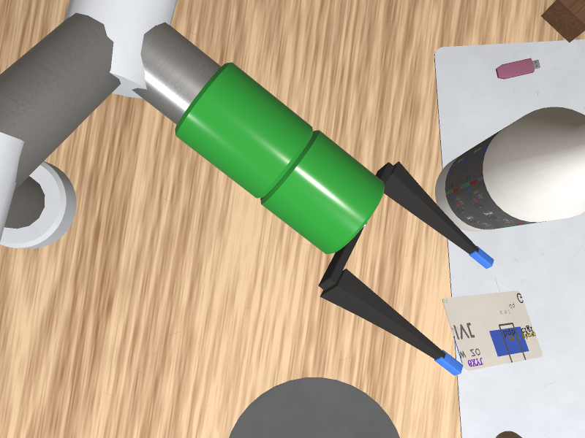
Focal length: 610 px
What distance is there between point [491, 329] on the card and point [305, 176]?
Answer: I get 19 cm.
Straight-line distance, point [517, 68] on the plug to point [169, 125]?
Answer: That's roughly 34.7 cm.
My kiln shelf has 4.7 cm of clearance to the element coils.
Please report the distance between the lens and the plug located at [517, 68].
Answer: Roughly 59.6 cm.
